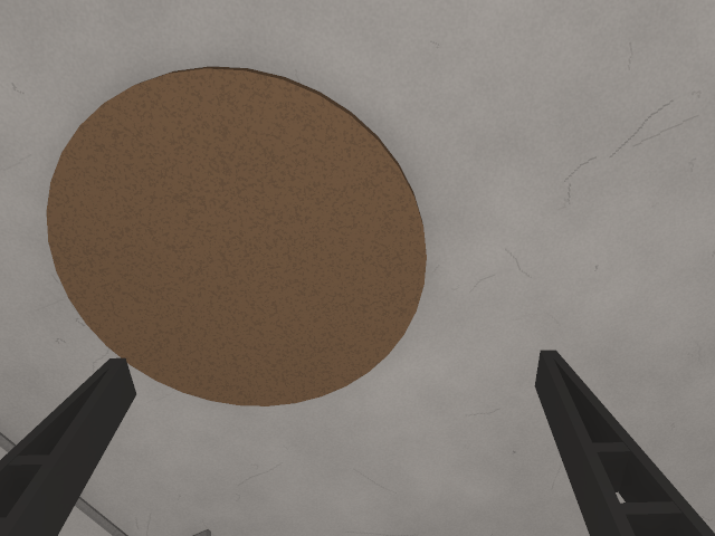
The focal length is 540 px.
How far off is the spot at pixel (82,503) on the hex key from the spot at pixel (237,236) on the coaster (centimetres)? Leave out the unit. 12.6
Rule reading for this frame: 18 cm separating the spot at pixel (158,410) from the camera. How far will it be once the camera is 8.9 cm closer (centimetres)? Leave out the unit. 9.1
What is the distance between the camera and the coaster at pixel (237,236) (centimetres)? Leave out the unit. 14.5
